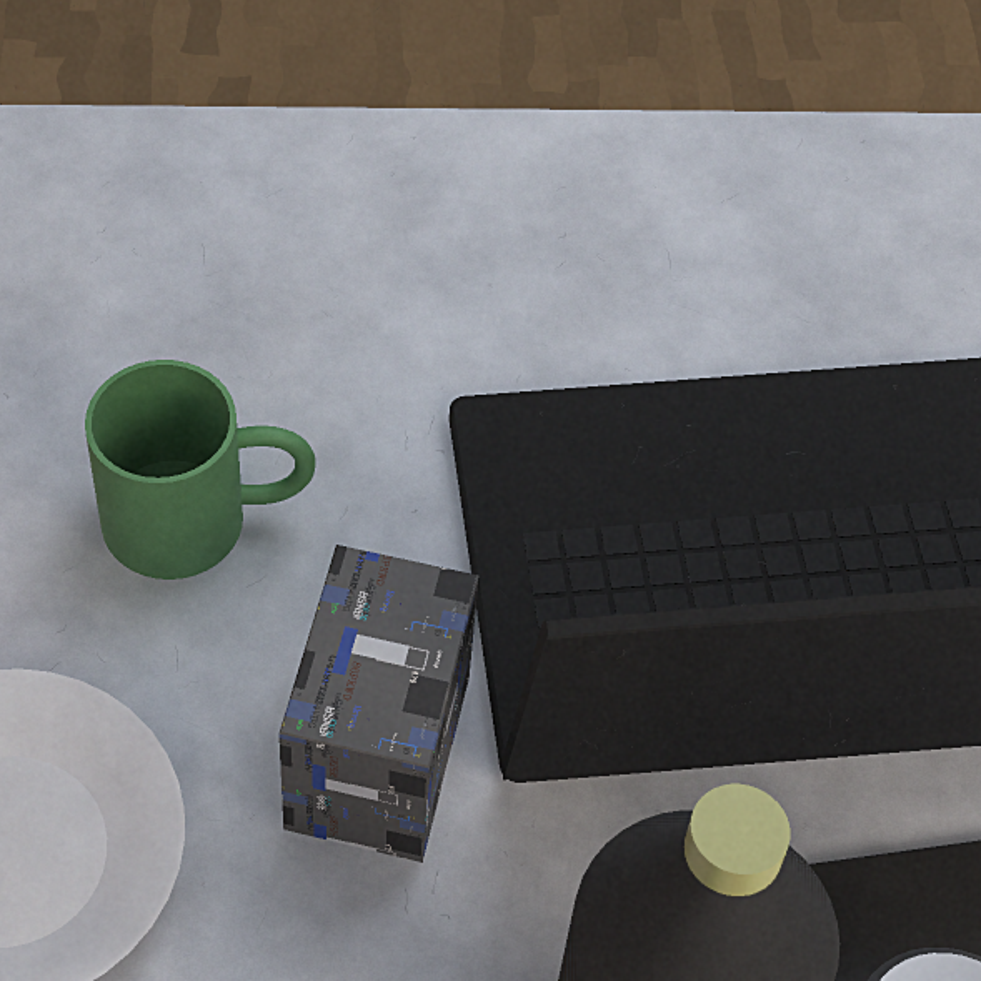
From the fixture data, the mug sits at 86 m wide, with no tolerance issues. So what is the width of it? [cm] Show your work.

86 m can't be right, so I'll go by the picture.
Depth ≈ 107.2 cm
Edges: (100, 525), (233, 409)
Size in the image = sqrt((233 - 100)^2 + (525 - 409)^2) = 176 px
Focal length ≈ 2240 px
Actual size = depth * size in the image / focal length = 107.2 * 176 / 2240 = 8.4 cm
